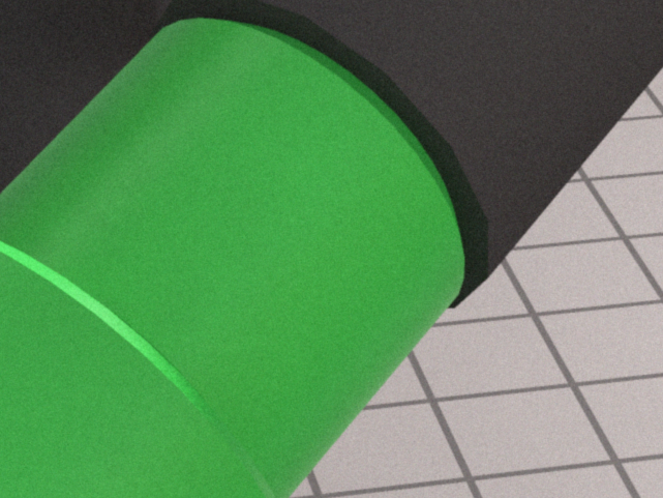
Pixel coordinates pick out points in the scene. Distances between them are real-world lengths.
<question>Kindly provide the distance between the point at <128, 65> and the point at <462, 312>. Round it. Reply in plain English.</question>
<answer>roughly 24 inches</answer>
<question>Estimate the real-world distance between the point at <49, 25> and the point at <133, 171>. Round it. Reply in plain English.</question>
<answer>Approximately 9 inches.</answer>
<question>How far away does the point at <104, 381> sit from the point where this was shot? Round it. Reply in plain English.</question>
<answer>Roughly 10 inches.</answer>
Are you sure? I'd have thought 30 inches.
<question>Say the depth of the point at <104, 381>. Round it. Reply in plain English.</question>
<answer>10 inches.</answer>
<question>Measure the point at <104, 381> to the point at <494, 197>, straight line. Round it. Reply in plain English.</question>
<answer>Close to 2 inches.</answer>
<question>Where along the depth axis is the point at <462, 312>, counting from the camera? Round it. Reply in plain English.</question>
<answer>That's 35 inches.</answer>
